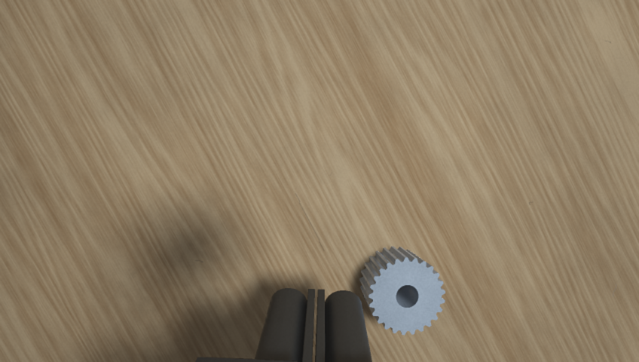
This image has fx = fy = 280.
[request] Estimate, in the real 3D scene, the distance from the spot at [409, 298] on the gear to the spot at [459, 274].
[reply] 3 centimeters
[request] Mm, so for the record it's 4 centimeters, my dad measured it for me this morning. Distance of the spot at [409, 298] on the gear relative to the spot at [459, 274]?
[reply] 4 centimeters
